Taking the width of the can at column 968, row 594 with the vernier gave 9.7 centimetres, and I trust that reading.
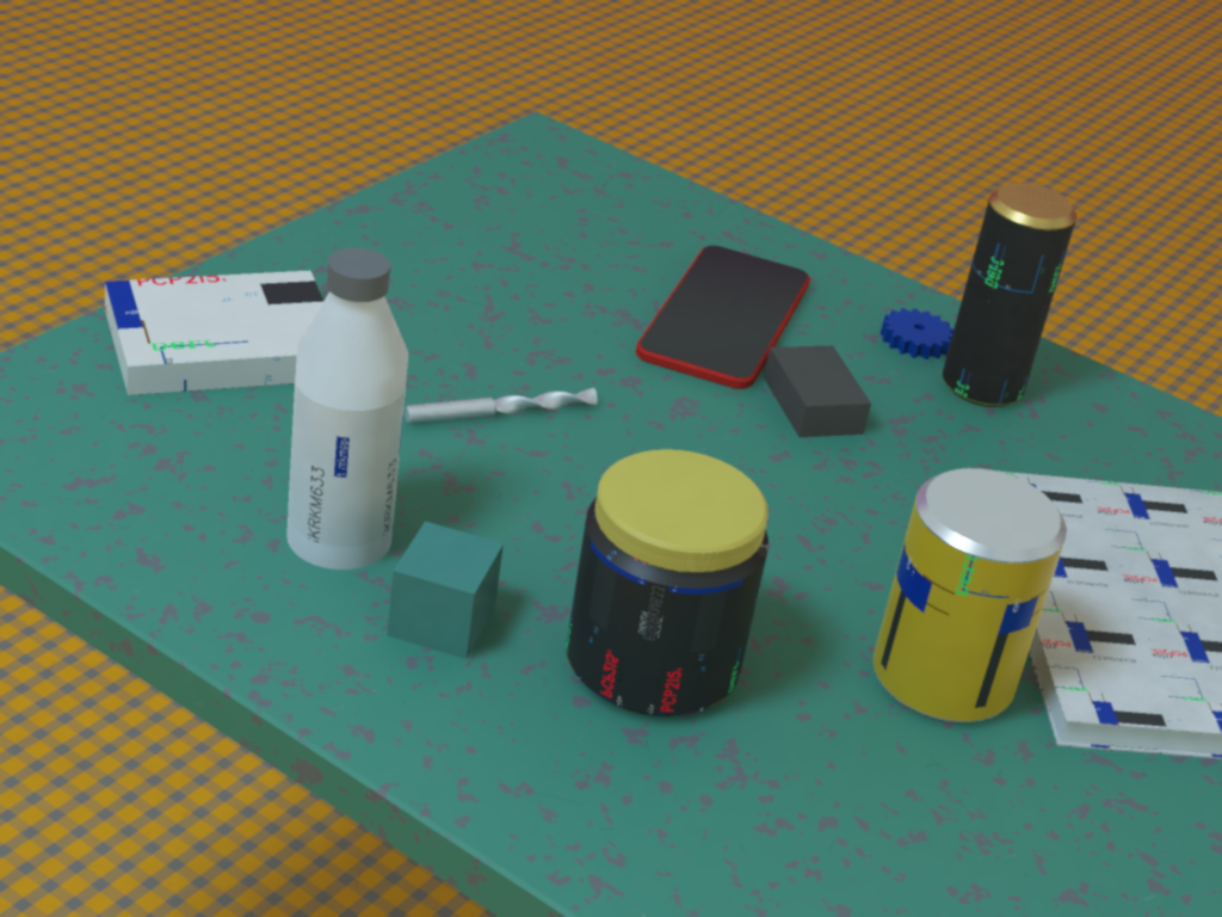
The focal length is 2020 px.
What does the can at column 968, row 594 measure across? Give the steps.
True size = 9.7 cm, as given
Answer: 9.7 cm
